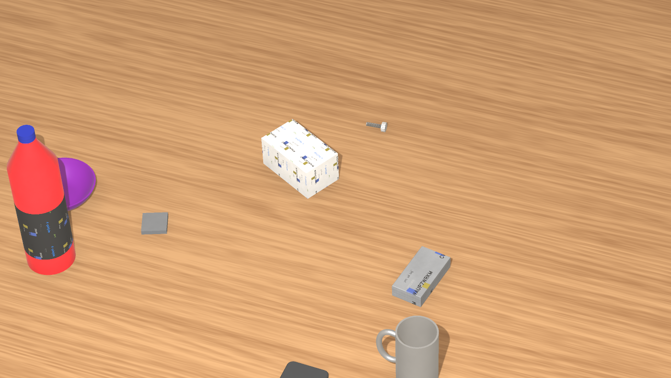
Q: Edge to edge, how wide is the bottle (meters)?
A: Around 0.09 m
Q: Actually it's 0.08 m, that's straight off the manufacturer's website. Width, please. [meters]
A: 0.08 m
